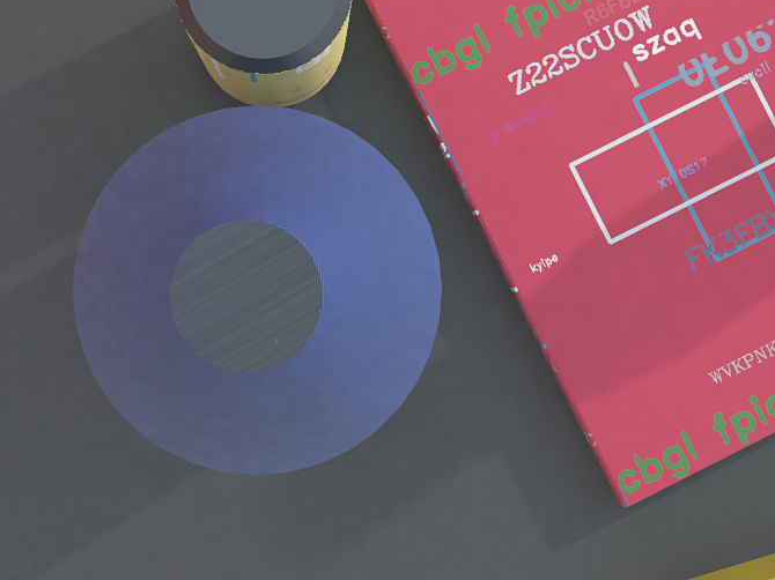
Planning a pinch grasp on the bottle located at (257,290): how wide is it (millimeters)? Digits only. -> 86
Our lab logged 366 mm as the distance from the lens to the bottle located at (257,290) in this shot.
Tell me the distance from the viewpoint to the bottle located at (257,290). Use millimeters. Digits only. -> 366
